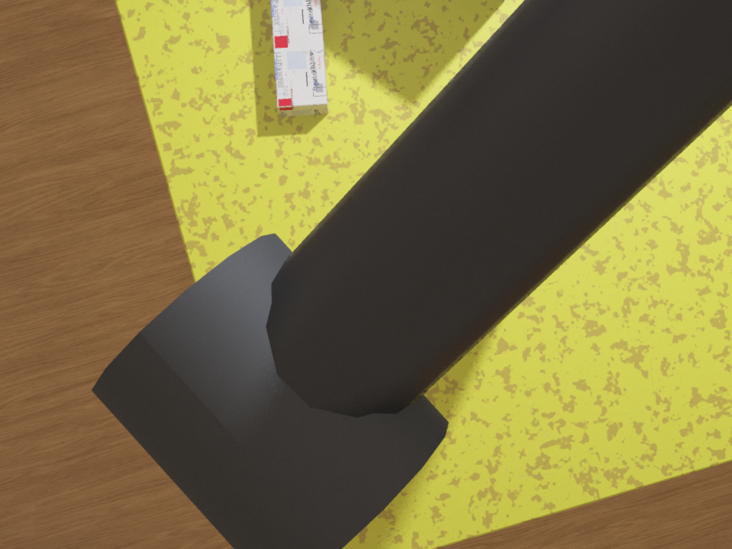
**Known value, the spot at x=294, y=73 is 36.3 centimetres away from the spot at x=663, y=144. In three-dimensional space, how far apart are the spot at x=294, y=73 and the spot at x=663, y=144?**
36.3 centimetres

